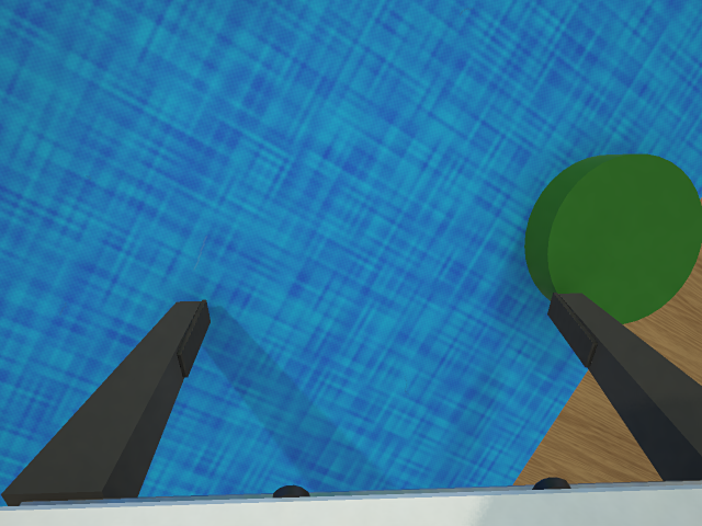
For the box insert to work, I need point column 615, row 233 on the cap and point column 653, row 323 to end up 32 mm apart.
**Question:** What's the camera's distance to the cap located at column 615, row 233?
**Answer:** 115 mm

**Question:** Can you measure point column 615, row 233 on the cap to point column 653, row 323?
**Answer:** 1412 mm

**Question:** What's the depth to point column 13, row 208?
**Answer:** 101 mm

